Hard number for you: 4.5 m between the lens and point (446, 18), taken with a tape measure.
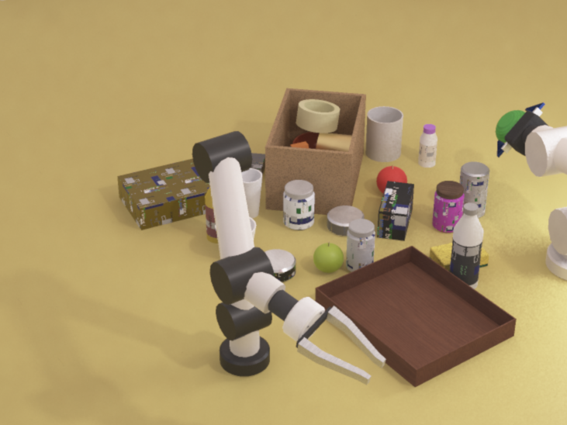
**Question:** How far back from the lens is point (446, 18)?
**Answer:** 4.5 m

